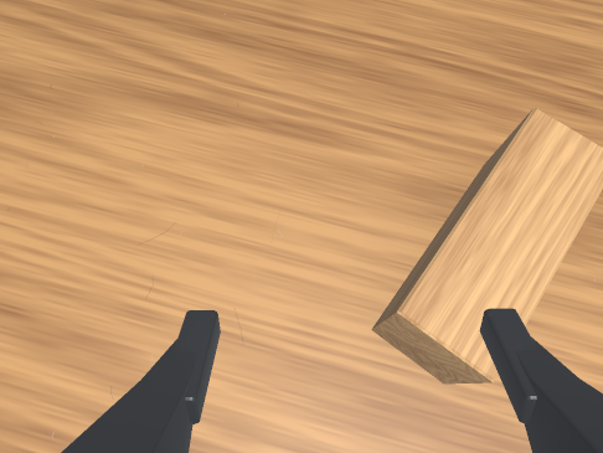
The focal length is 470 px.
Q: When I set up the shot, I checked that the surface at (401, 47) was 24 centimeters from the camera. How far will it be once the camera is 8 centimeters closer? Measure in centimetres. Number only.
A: 16
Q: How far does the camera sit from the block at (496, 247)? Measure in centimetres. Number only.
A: 15.4
